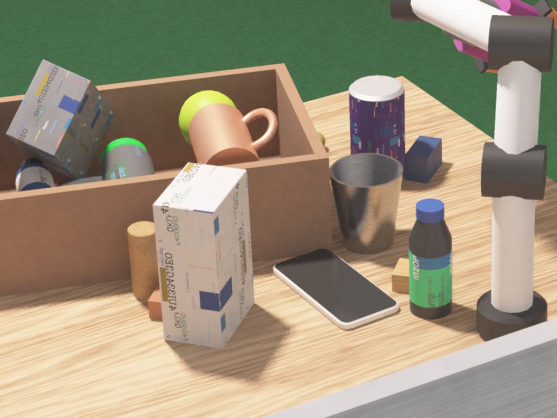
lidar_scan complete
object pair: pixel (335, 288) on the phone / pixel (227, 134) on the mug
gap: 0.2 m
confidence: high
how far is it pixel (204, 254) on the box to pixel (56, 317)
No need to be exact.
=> 0.2 m
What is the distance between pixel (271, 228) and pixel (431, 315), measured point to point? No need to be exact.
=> 0.2 m
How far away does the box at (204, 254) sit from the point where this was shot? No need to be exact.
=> 1.8 m
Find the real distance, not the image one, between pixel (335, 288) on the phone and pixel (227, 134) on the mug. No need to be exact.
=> 0.2 m
